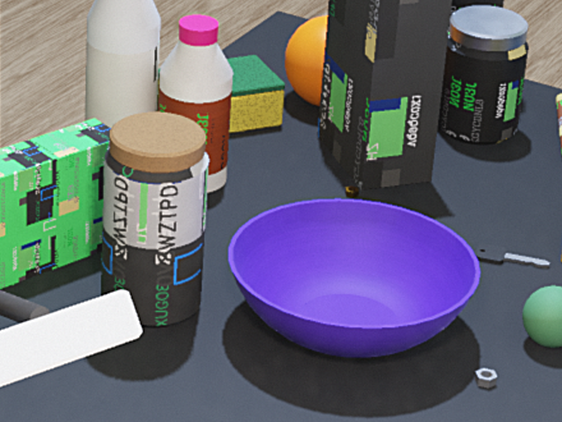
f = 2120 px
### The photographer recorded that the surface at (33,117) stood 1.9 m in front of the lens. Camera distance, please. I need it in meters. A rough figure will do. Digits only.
1.9

